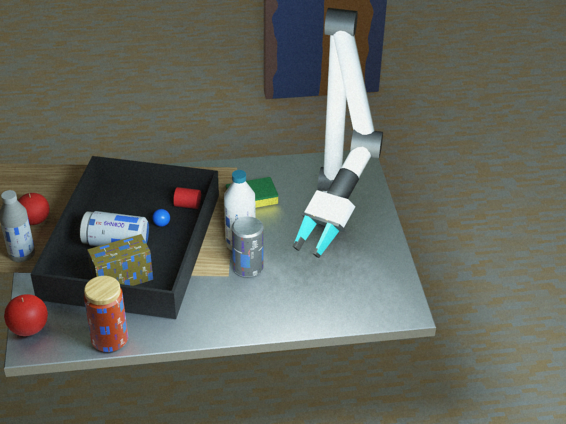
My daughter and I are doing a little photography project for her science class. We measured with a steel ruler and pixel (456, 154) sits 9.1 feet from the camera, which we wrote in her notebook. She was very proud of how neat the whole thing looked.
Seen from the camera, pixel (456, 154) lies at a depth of 9.1 feet.
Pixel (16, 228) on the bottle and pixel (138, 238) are 0.7 feet apart.
